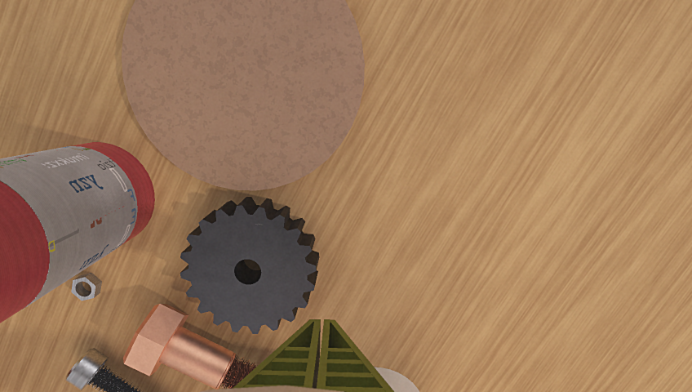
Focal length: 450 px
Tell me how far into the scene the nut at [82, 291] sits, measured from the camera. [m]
0.19 m.
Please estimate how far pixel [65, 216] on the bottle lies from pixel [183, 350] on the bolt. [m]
0.075 m.
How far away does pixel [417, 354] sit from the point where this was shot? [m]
0.195 m.
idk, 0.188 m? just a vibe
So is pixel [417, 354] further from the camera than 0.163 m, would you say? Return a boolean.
True
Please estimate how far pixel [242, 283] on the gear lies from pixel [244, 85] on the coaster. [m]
0.076 m.
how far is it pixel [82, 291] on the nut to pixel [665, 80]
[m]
0.247 m.
